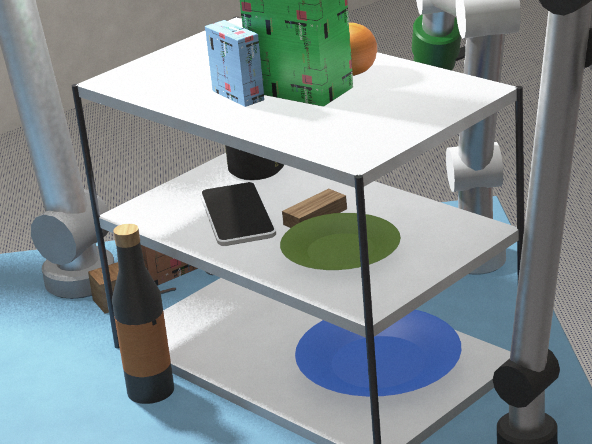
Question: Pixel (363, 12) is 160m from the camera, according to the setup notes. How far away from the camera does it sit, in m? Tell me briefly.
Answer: About 5.48m, going by the photo. Is 160m a typo?

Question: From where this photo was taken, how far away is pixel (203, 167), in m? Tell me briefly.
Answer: I'd estimate 1.96m.

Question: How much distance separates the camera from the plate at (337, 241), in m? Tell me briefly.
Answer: Roughly 1.73m from the viewpoint.

